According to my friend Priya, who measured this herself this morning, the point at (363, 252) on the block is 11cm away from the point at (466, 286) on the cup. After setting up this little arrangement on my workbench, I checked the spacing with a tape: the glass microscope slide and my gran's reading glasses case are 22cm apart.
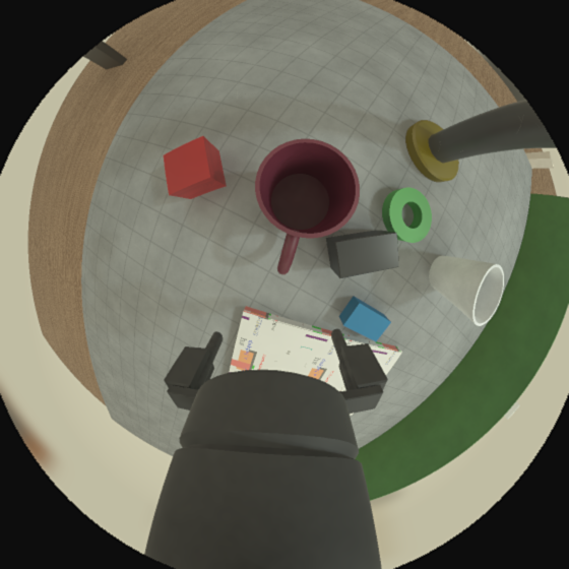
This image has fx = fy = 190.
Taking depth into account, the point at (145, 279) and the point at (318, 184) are 22cm apart.
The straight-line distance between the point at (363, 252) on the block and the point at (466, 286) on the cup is 11cm.
